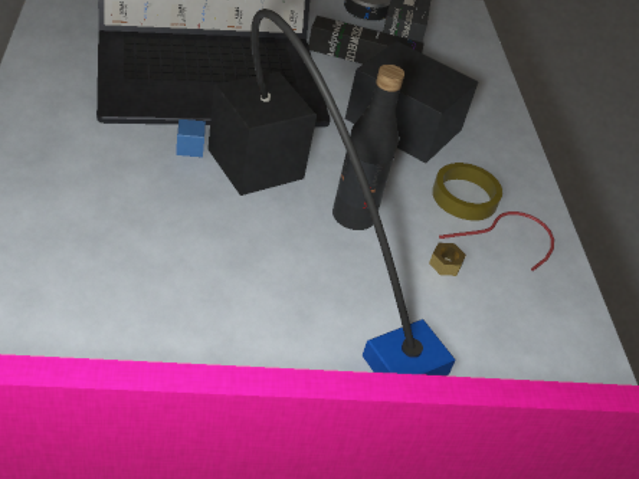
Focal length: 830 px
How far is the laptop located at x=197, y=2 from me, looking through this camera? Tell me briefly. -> I'd say 1324mm.
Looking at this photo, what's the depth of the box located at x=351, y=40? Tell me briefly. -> Depth: 1358mm.
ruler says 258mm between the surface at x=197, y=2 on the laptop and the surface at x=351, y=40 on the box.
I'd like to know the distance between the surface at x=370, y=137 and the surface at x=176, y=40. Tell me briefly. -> Straight line: 478mm.
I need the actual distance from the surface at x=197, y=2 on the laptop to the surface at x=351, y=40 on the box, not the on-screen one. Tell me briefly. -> From what you told me, 258mm.
